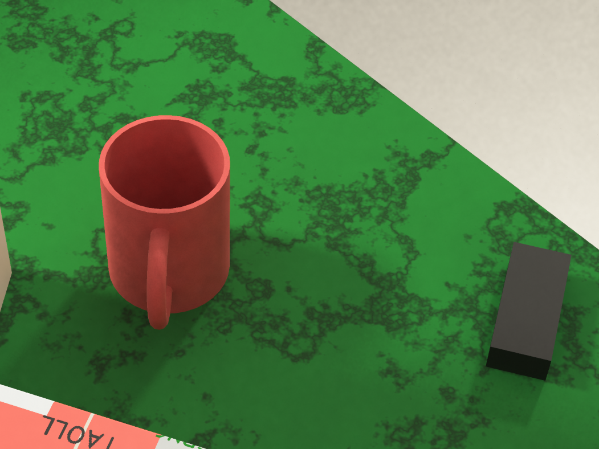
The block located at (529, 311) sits 0.83 metres from the camera.
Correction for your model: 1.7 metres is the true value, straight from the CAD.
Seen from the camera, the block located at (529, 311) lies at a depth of 1.7 metres.
